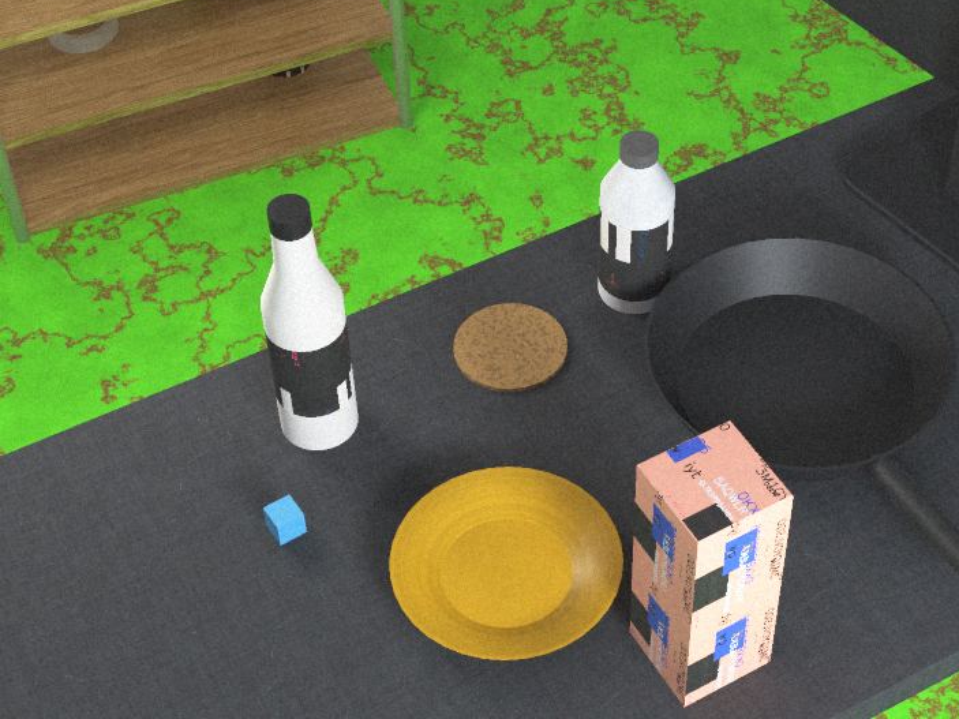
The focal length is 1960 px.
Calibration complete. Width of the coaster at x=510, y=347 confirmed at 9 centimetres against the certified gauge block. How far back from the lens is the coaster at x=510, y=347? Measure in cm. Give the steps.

Real span = 9.0 cm (your figure)
Endpoints: (453, 347), (566, 347)
Span in pixels = 566 - 453 = 113 px
Distance = focal length × real span / span in pixels = 1960 × 9.0 / 113 = 156.1 cm
